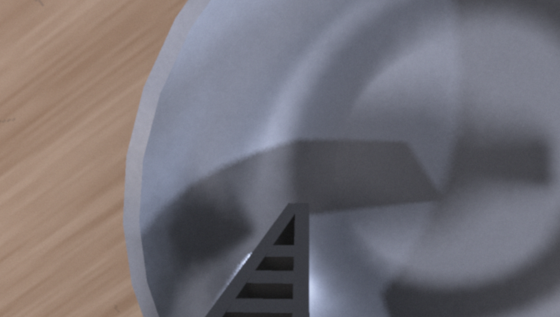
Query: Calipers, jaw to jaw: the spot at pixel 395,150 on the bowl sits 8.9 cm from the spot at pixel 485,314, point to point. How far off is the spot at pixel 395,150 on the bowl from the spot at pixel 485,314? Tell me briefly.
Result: 8.9 cm, going by the figure you gave.
